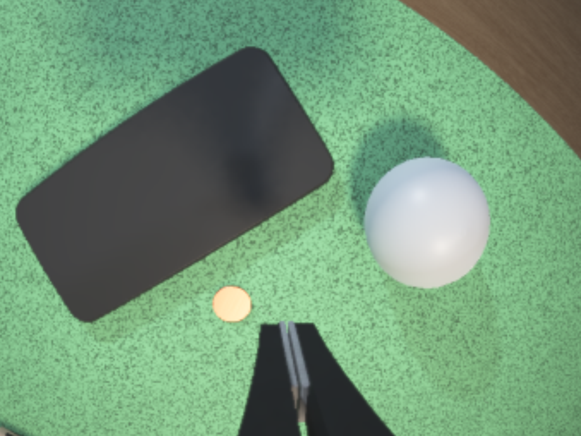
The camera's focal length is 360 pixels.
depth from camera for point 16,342 15.9 centimetres
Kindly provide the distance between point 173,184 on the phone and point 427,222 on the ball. 10.8 centimetres
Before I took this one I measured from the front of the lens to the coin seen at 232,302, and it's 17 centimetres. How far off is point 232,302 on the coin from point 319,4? 15.7 centimetres
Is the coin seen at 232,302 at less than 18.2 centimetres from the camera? yes
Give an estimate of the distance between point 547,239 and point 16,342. 34 centimetres
